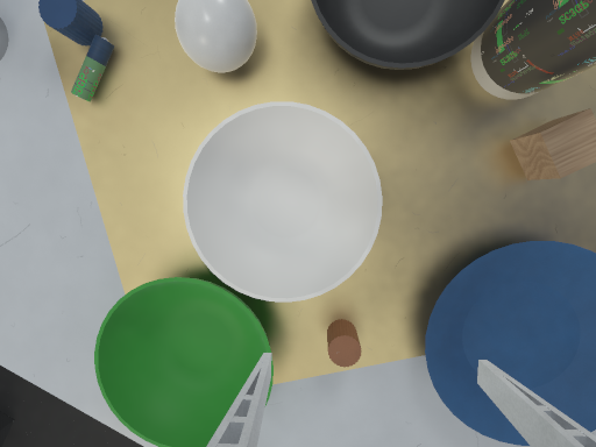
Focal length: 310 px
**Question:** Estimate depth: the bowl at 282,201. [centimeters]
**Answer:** About 25.9 centimeters.

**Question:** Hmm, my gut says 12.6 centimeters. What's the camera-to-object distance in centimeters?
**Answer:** About 25.9 centimeters.

